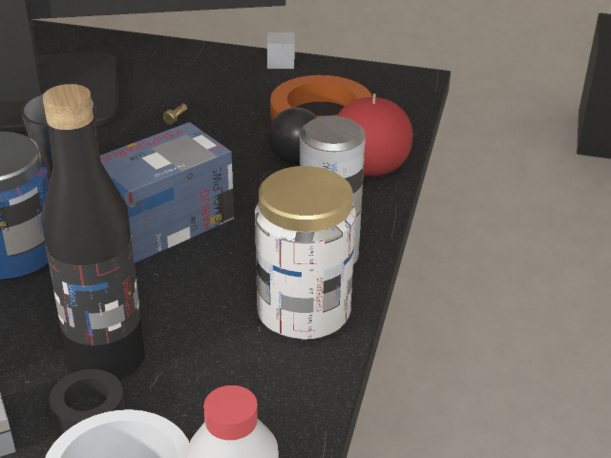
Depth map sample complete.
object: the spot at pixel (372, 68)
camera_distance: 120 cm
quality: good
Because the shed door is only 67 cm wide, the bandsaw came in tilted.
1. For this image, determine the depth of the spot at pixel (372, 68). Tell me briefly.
From what you told me, 120 cm.
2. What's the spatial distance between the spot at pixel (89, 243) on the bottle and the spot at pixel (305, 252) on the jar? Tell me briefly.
16.4 cm
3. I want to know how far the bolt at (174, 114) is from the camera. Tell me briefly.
The depth is 107.4 cm.
